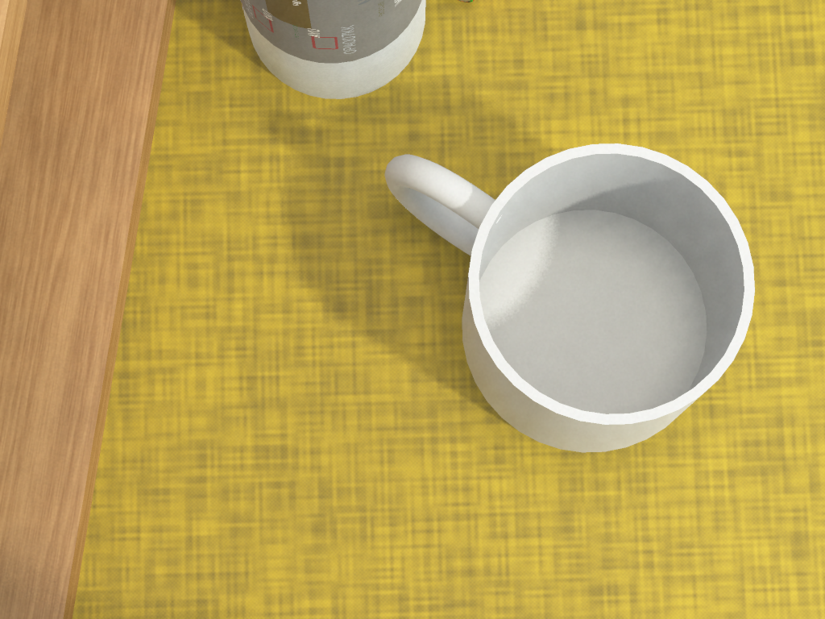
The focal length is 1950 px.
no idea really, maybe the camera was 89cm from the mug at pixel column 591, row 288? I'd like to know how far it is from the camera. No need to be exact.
63cm
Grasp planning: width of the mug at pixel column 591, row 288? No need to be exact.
9cm
